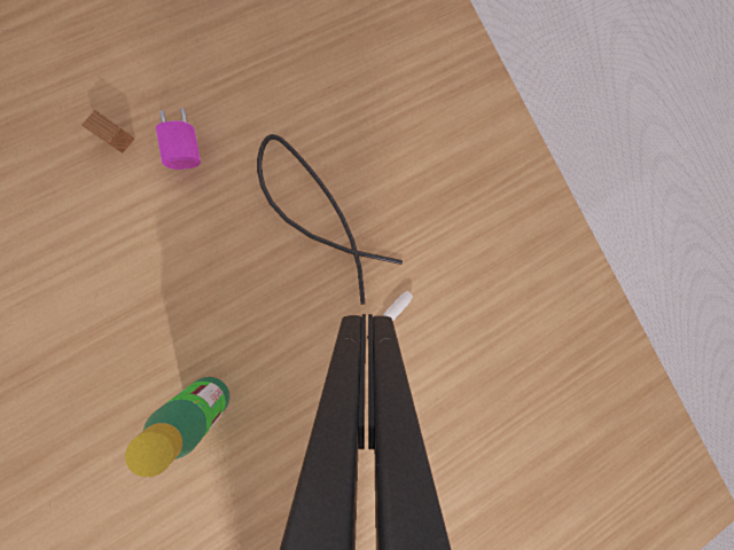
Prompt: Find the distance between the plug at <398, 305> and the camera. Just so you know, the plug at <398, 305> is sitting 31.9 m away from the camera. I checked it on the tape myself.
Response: Roughly 31.9 centimeters. The 31.9 m figure must have the wrong number or unit.

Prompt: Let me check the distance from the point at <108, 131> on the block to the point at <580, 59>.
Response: They're about 177.3 centimeters apart.

